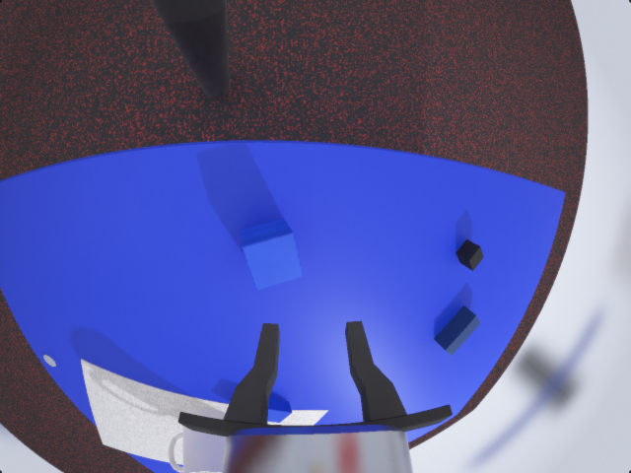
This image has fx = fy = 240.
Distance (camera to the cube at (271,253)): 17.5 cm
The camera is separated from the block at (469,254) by 28.2 cm.
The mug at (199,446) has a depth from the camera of 20.6 cm.
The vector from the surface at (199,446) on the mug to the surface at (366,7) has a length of 128.2 cm.
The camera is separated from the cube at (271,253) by 17.5 cm.
